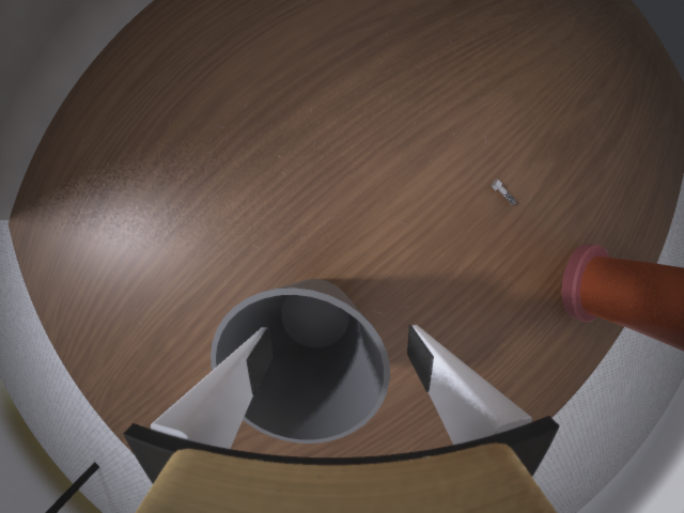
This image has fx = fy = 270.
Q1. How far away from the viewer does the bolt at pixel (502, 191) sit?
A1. 207 millimetres.

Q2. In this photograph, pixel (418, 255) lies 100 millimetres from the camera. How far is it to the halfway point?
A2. 50 millimetres.

